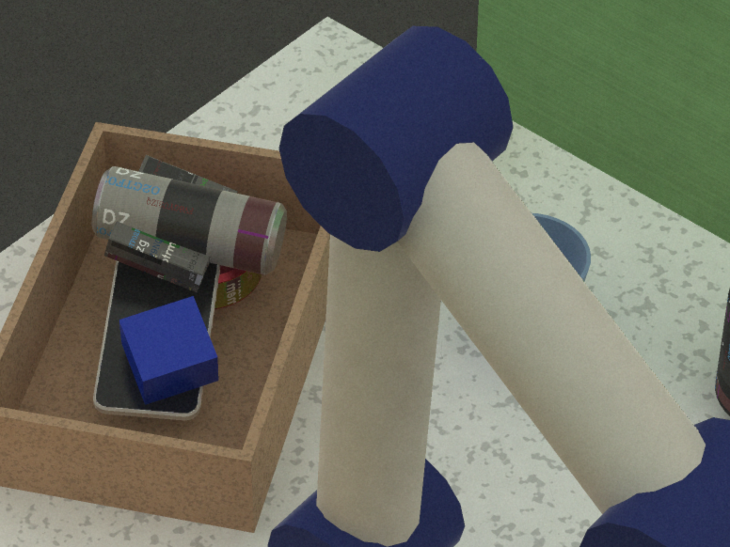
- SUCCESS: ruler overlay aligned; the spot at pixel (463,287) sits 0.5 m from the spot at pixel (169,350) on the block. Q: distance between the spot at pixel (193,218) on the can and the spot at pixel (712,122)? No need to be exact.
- About 0.6 m.
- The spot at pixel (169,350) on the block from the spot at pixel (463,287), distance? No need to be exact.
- 0.5 m.
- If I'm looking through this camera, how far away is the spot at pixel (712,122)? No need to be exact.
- About 2.2 m.
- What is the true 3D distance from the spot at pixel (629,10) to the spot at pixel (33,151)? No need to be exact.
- About 1.3 m.
